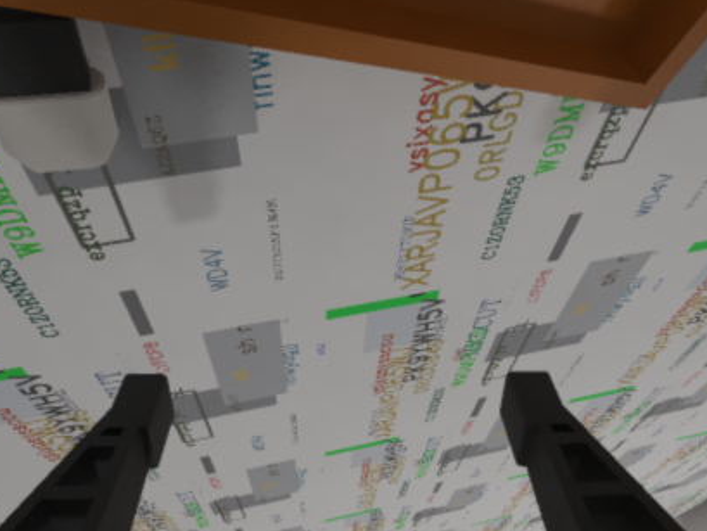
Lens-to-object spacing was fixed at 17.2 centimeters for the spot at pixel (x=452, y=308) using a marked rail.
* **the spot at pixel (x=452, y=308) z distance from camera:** 17.2 centimeters.
